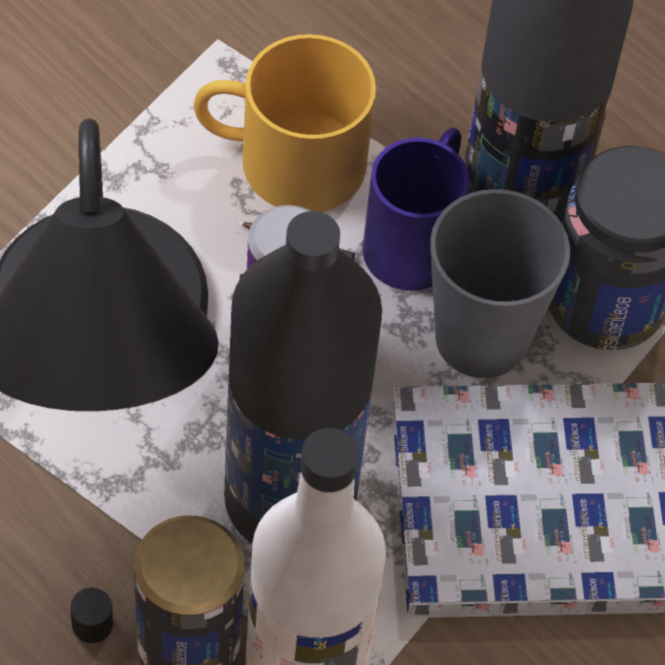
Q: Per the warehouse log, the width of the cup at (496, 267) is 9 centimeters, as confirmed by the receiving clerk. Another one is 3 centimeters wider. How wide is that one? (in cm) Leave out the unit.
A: 12
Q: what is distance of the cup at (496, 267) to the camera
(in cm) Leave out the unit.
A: 170
